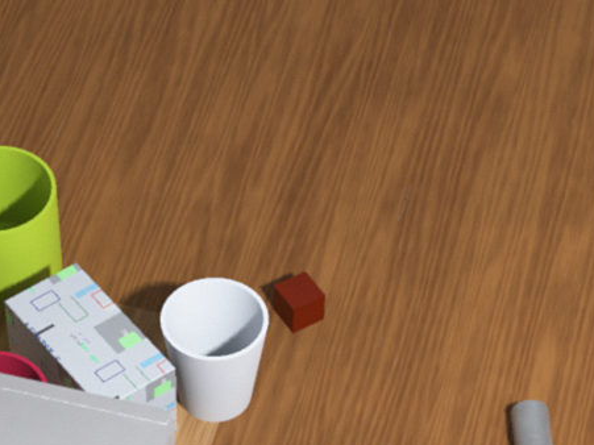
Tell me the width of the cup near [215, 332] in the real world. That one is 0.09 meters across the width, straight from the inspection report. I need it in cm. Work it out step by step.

True size = 9.0 cm, as given
There's nothing to calculate: the width is 9.0 cm.
